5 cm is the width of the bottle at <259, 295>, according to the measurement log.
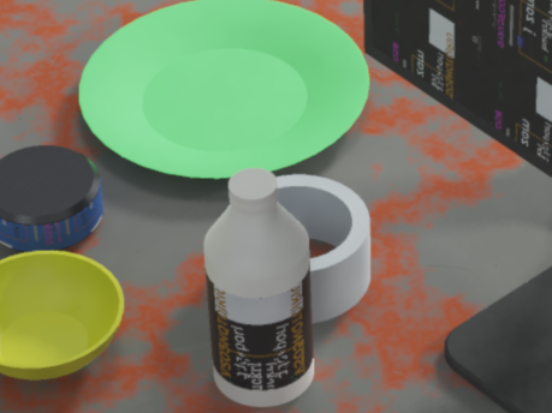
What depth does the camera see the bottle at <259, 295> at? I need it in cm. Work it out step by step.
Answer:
Physical span ≈ 5.0 cm (your figure)
Edges: (207, 290), (309, 284)
Span in the image = sqrt((309 - 207)^2 + (290 - 284)^2) = 102 px
Focal length ≈ 2440 px
Distance from the camera = focal length * physical span / span in the image = 2440 * 5.0 / 102 = 119.6 cm
